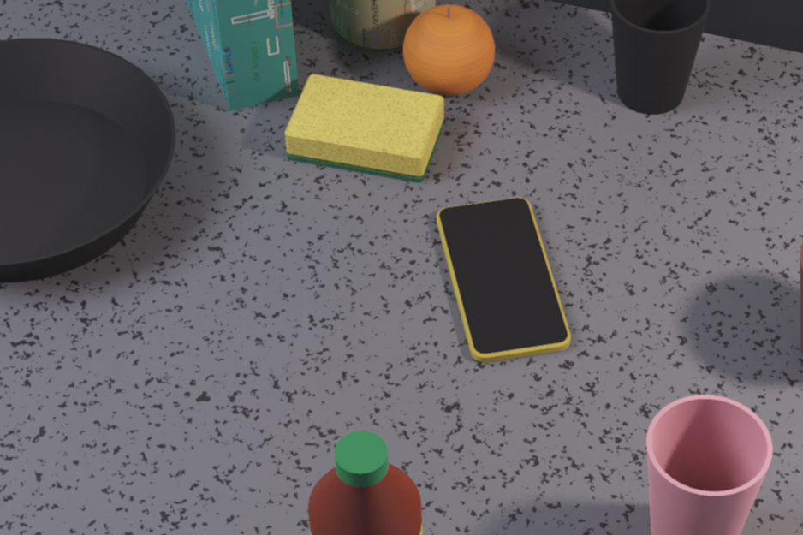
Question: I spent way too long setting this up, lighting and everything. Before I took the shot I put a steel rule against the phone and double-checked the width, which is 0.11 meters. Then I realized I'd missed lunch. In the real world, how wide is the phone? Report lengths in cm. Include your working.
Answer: Actual size ≈ 11.0 cm (given)
Answer: 11.0 cm
